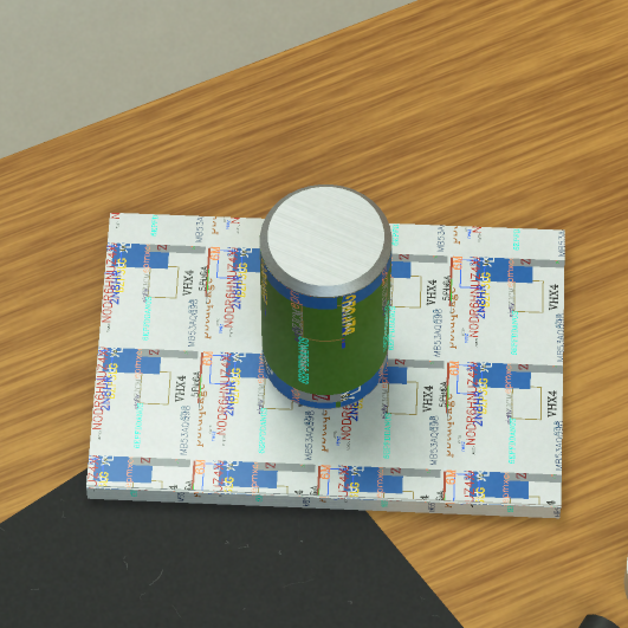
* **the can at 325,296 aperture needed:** 0.06 meters
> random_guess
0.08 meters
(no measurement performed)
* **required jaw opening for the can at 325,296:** 0.06 meters
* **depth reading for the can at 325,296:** 1.76 meters
